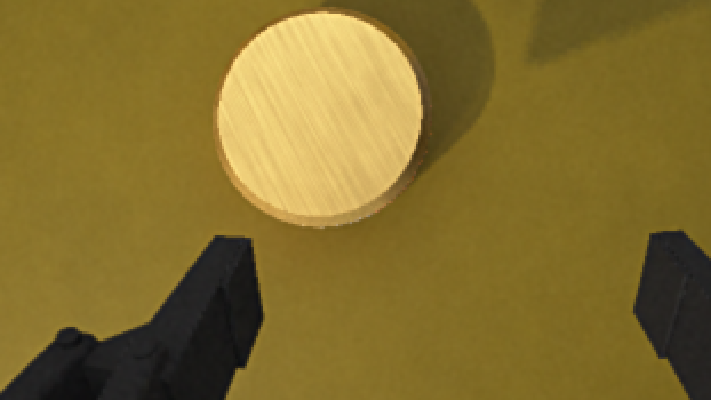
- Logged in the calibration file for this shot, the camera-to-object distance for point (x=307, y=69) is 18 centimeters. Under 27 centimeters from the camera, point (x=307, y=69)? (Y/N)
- Y
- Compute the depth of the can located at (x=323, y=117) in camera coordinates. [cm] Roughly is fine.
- around 18 centimeters
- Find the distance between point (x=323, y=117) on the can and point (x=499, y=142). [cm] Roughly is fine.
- around 7 centimeters
